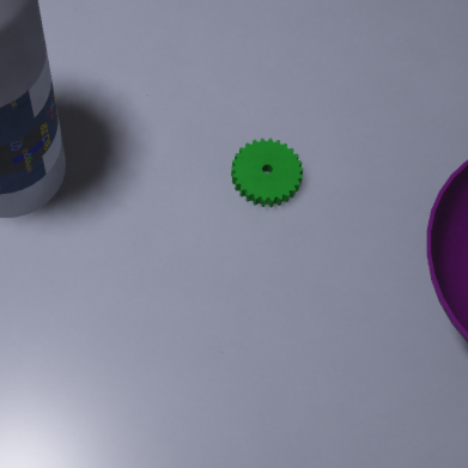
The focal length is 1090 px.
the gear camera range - 32.5 in.
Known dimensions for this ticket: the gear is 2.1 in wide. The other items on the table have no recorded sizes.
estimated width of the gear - 2.1 in.
